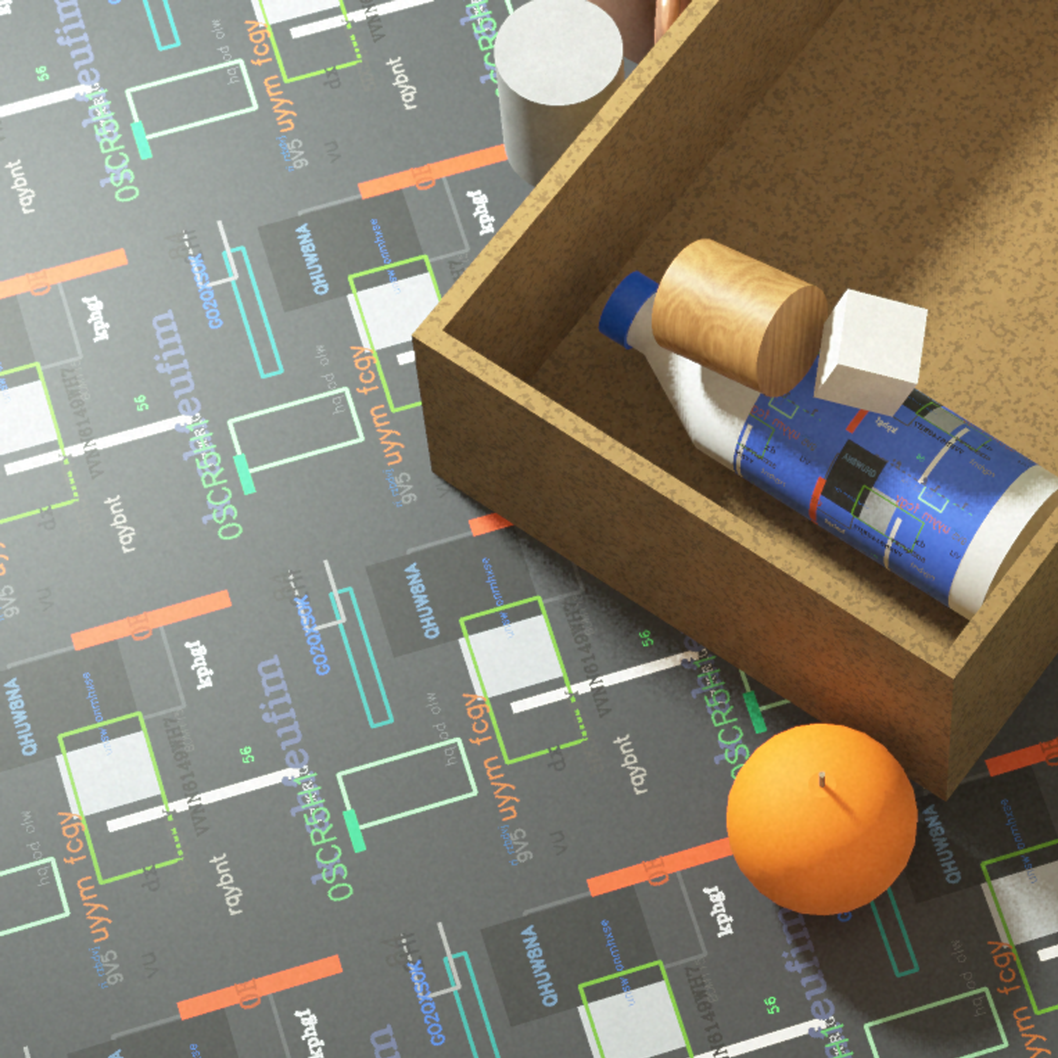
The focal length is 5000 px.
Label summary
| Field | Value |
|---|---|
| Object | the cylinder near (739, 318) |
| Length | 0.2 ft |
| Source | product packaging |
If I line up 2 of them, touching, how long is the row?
Going by the figure you gave, it's 0.4 ft.

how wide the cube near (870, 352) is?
0.1 ft

